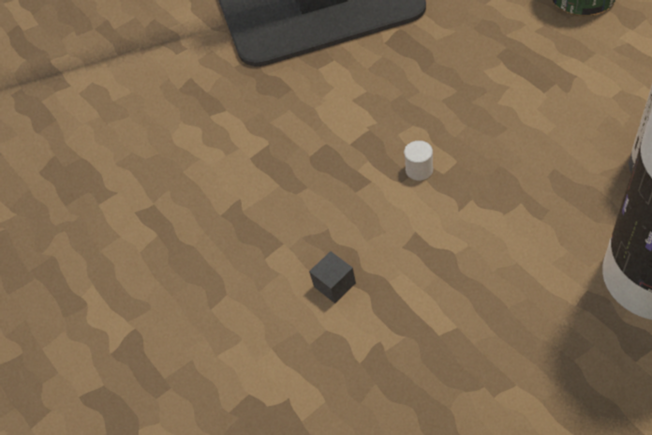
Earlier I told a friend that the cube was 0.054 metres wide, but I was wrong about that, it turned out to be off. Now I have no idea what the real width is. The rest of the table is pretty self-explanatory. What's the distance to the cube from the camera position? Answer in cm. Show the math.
True size ≈ 3.4 cm
Opposite edges: (318, 262), (346, 291)
Size in the image = √((346 - 318)² + (291 - 262)²) = 40 px
Focal length ≈ 730 px
Distance from the camera = focal length · true size / size in the image = 730 · 3.4 / 40 = 62.0 cm
